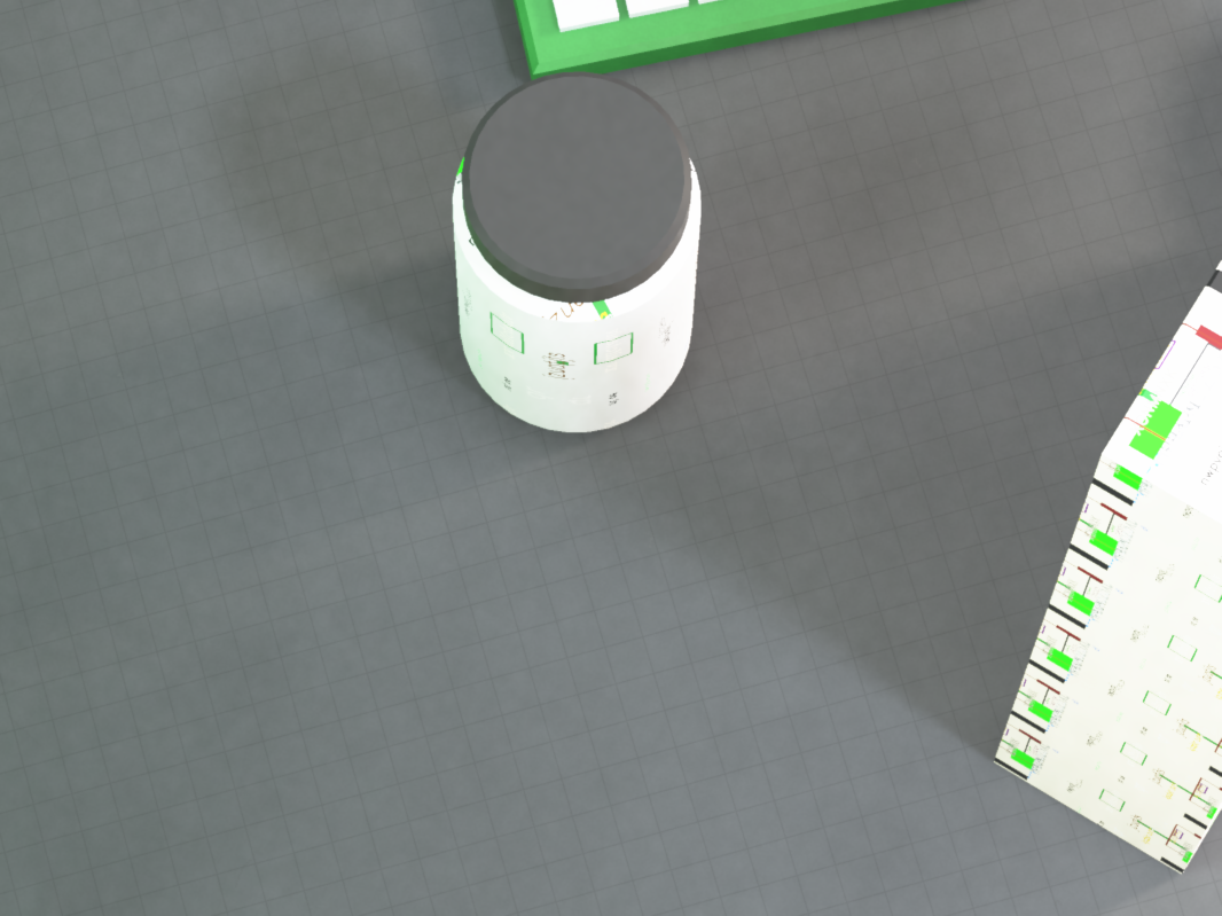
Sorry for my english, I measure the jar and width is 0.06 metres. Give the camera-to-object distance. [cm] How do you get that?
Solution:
Real size ~ 6.0 cm, as given
Edges: (455, 252), (696, 252)
Size in pixels = 696 - 455 = 241 px
Focal length ~ 5070 px
Depth = focal length * real size / size in pixels = 5070 * 6.0 / 241 = 126.2 cm
